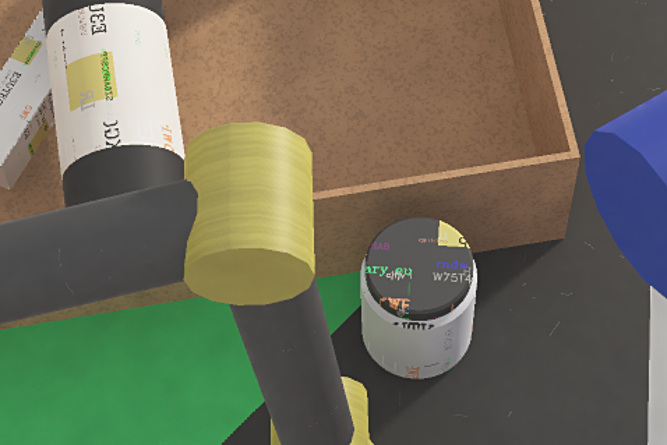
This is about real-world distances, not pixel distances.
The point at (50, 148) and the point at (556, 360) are 0.41m apart.
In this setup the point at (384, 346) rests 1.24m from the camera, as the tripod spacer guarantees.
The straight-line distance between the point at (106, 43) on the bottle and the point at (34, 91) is 0.11m.
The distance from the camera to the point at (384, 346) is 1.24m.
